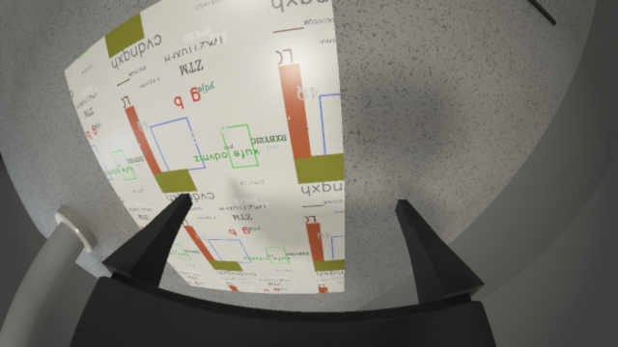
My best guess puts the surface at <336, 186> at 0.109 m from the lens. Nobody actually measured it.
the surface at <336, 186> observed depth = 0.143 m
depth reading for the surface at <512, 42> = 0.078 m
